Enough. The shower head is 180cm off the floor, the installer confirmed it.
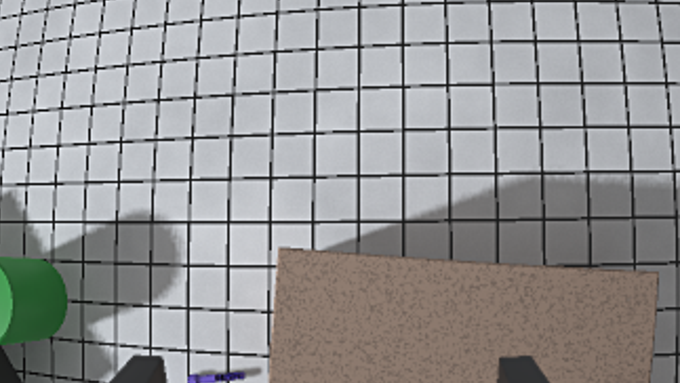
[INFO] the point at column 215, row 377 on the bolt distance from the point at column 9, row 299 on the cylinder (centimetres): 10
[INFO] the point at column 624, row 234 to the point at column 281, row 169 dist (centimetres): 16
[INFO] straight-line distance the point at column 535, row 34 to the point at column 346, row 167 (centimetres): 11
